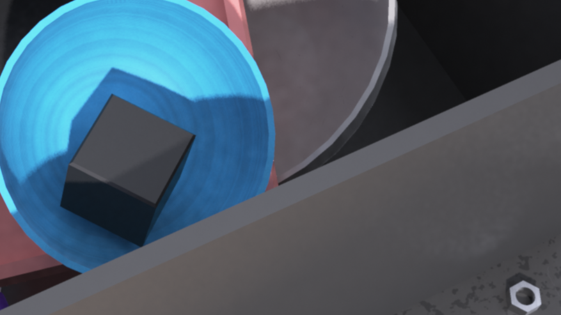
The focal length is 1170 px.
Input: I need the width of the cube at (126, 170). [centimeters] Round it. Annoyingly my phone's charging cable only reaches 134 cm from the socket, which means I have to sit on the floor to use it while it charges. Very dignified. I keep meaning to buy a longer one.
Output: 4
